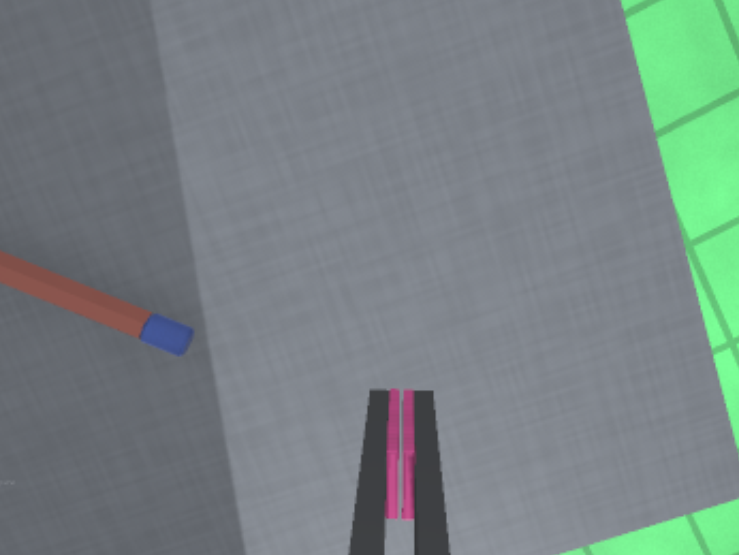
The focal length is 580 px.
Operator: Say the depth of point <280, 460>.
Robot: 206 mm
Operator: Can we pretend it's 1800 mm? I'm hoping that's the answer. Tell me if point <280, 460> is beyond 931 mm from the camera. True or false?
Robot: false
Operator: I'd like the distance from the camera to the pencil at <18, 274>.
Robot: 183 mm
